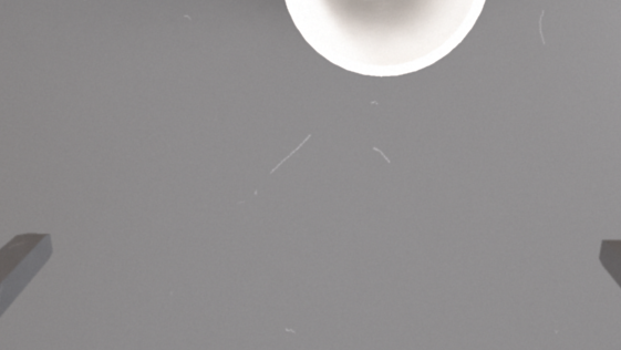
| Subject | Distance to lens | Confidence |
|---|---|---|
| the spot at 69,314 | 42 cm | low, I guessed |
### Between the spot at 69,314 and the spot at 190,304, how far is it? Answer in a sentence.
The 3D distance between the spot at 190,304 and the spot at 69,314 comes to 7.2 cm.

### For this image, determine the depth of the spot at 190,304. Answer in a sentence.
The spot at 190,304 sits 36.6 cm from the camera.

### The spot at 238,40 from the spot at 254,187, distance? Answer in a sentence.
A string stretched from the spot at 238,40 to the spot at 254,187 would measure 7.6 cm.

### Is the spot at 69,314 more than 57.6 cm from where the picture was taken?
no

